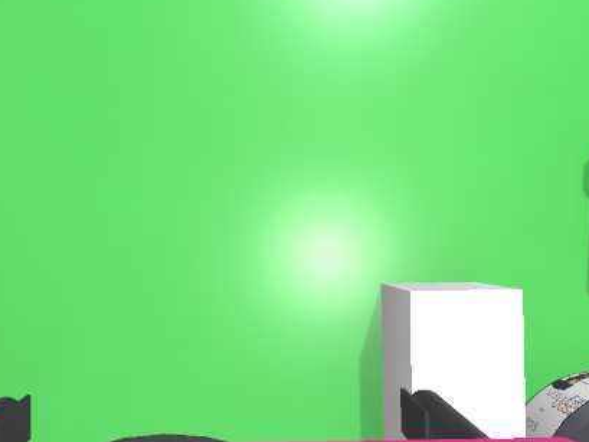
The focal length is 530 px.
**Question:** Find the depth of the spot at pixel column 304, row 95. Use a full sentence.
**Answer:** The scene depth at the spot at pixel column 304, row 95 is 24.3 centimetres.

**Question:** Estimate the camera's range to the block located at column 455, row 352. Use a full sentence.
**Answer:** The block located at column 455, row 352 is at a depth of 20.2 centimetres.

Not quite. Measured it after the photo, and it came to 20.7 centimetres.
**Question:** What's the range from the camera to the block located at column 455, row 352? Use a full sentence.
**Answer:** The distance between the lens and the block located at column 455, row 352 is 20.7 centimetres.

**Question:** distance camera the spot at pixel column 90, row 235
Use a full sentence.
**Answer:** The distance between the lens and the spot at pixel column 90, row 235 is 23.7 centimetres.

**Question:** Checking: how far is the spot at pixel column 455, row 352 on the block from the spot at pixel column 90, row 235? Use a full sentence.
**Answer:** The 3D distance between the spot at pixel column 455, row 352 on the block and the spot at pixel column 90, row 235 comes to 16.5 centimetres.

